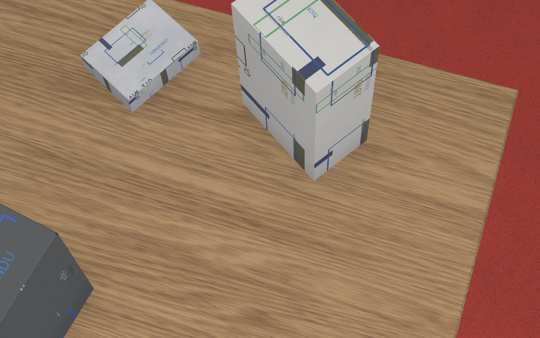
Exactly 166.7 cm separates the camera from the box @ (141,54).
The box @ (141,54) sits 166.7 cm from the camera.
